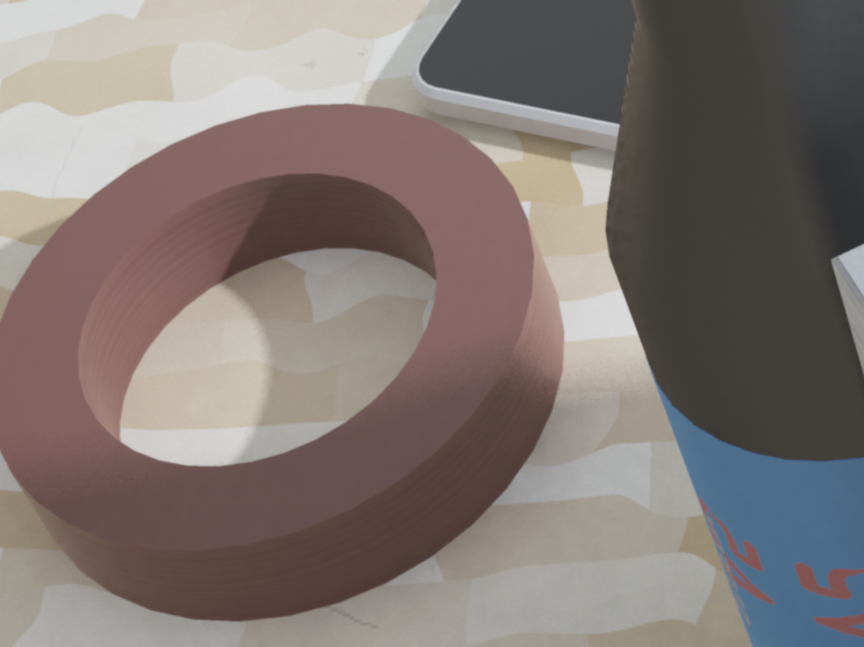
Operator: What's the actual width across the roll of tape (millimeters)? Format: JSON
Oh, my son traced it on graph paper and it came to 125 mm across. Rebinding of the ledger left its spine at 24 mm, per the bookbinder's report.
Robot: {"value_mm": 125}
